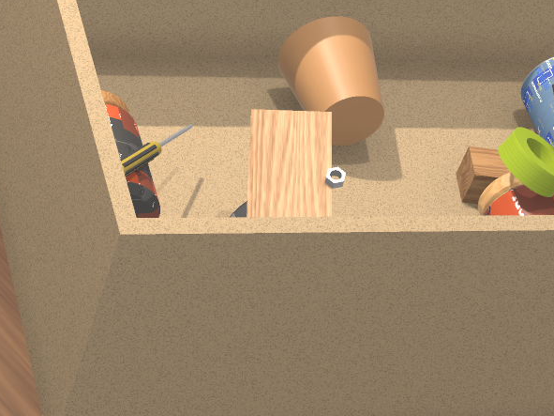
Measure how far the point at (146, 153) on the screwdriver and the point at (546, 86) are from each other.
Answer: 0.39 metres.
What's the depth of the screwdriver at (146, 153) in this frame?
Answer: 1.46 metres.
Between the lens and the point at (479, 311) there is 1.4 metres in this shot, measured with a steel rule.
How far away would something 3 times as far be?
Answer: 4.2 metres.
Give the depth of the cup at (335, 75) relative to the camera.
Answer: 1.65 metres.
